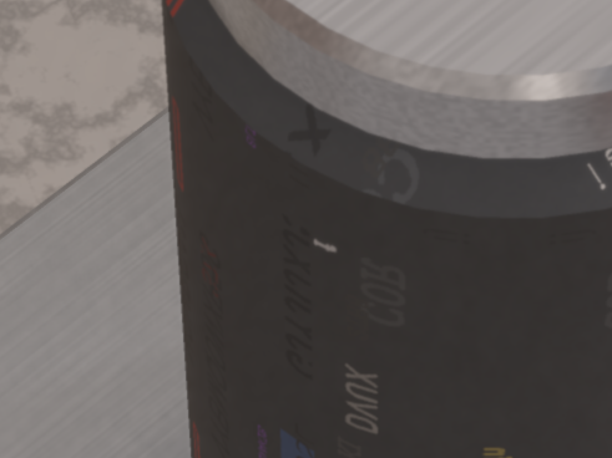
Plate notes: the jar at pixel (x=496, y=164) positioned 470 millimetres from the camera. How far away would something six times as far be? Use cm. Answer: 282 cm
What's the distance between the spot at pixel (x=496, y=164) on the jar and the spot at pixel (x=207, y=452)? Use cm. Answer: 10.4 cm
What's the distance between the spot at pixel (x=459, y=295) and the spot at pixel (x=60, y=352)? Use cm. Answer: 14.8 cm
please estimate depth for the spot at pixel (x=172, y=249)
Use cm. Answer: 63.2 cm
